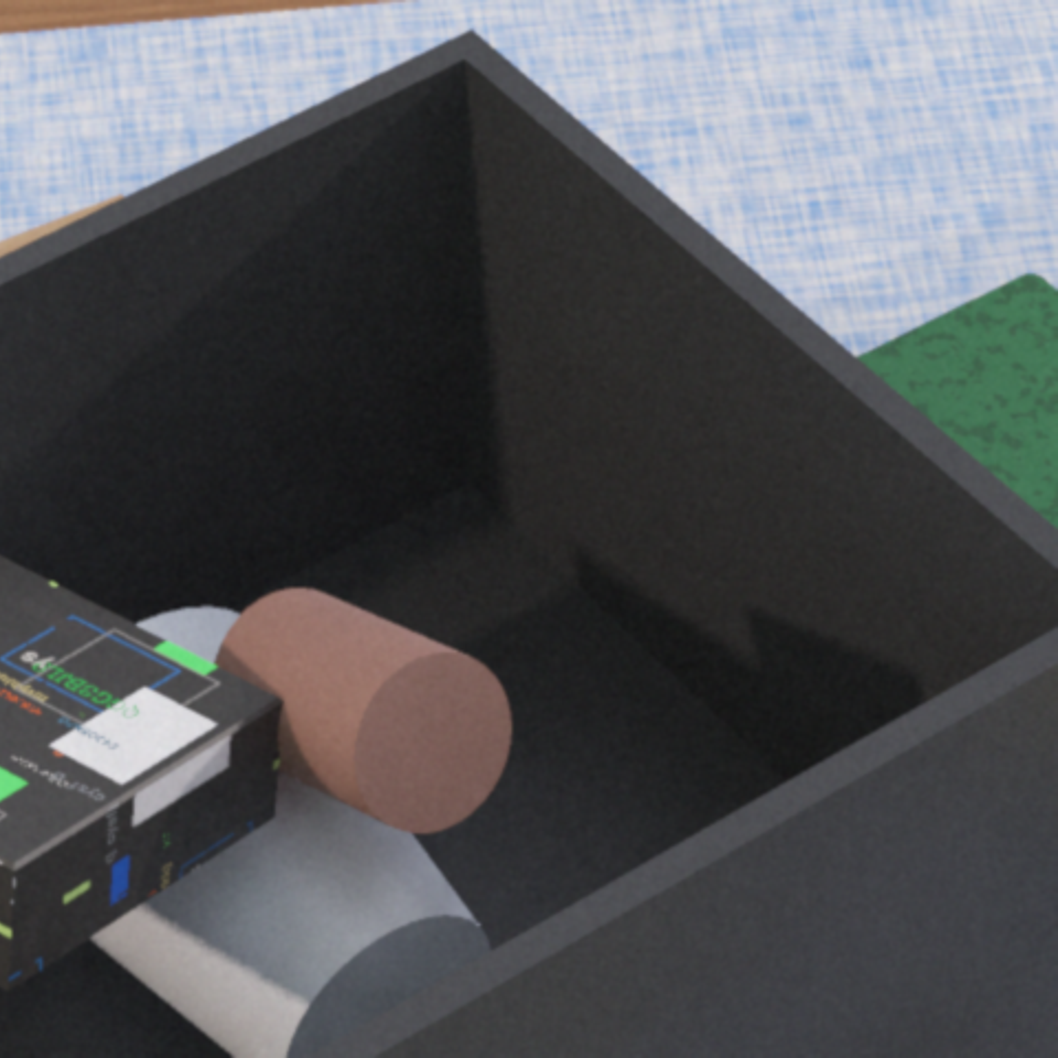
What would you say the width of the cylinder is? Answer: 3.2 centimetres
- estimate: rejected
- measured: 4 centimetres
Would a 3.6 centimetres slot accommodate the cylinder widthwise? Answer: nope
